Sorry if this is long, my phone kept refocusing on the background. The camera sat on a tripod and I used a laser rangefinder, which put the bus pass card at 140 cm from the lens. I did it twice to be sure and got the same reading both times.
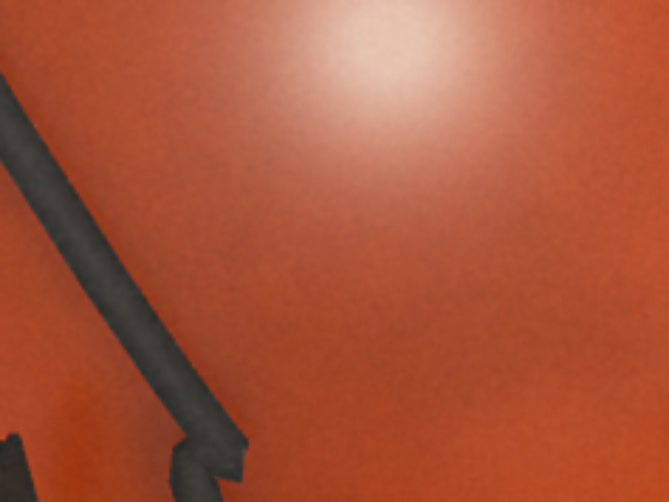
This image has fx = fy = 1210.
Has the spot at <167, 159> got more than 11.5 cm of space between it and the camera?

yes

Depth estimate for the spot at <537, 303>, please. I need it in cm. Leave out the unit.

15.1

